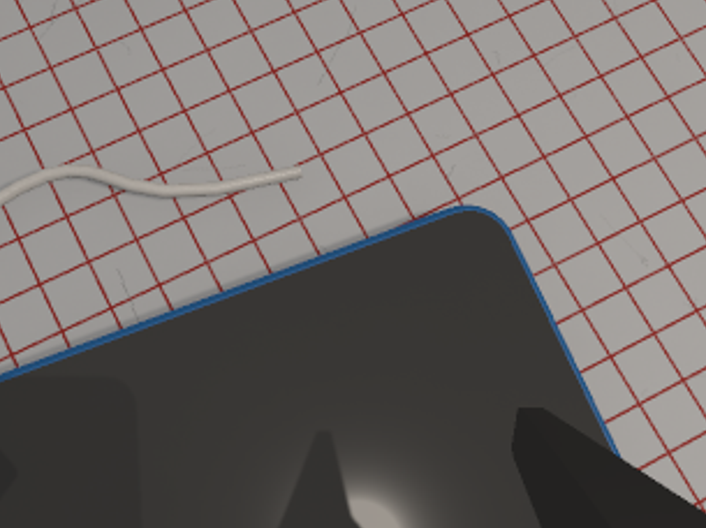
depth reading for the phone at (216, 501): 6.8 inches
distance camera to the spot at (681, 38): 9.2 inches
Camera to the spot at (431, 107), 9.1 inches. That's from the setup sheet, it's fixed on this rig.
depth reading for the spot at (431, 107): 9.1 inches
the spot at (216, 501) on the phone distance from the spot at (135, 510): 0.7 inches
